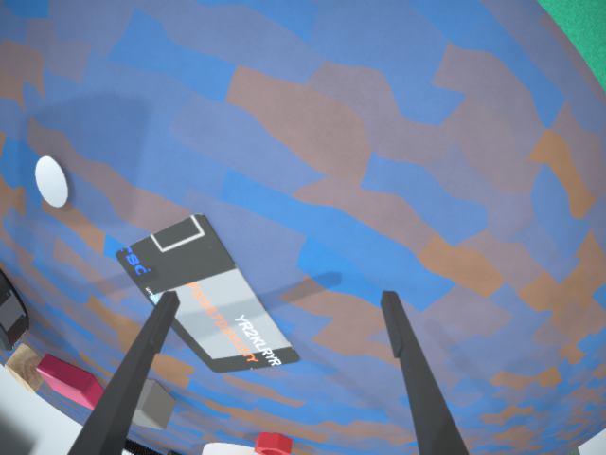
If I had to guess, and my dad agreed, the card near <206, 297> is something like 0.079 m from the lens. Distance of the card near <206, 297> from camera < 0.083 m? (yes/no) No
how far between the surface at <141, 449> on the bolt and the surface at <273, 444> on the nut 0.193 m
